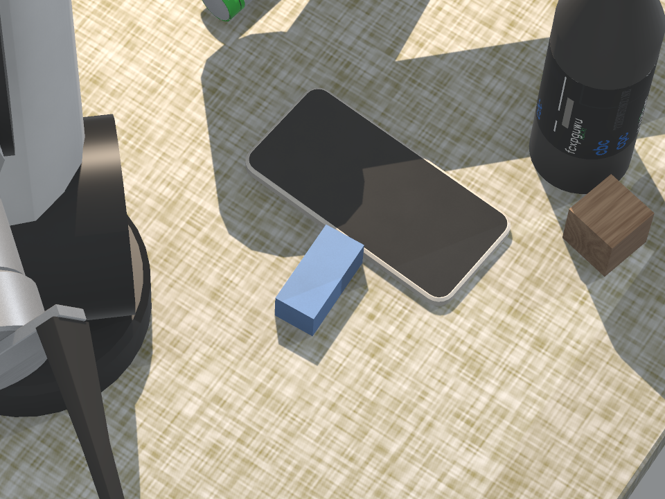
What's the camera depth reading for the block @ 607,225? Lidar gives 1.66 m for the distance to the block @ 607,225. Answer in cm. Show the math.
Depth = 166.0 cm (your figure)
No estimate is needed, so the answer is 166.0 cm.
